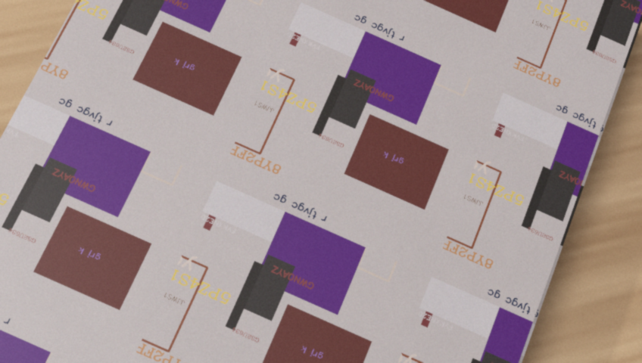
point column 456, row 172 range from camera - 521 millimeters
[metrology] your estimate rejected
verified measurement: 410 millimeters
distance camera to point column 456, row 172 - 410 millimeters
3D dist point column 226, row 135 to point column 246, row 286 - 37 millimeters
